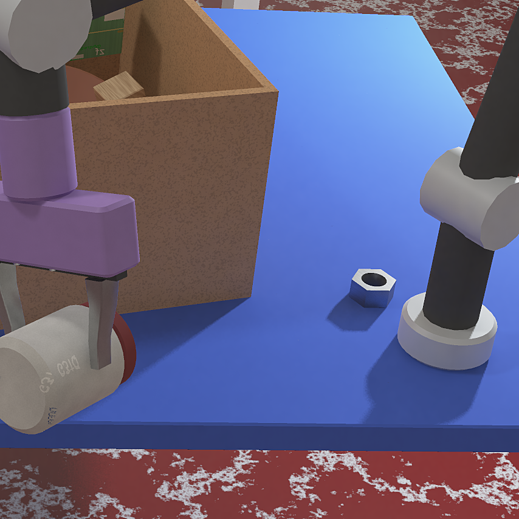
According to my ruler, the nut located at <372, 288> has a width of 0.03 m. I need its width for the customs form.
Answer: 0.03 m.
